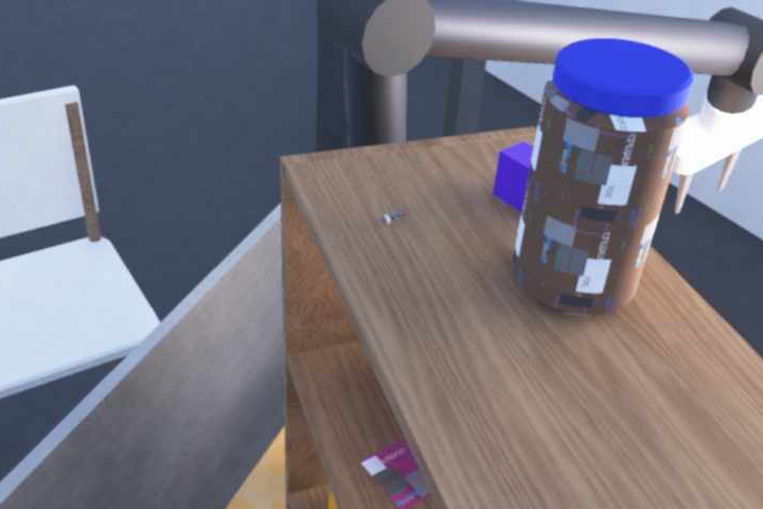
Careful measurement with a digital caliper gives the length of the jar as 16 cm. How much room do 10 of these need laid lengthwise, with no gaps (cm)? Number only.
160
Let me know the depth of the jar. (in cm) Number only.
45.2
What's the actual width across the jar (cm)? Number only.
7.5
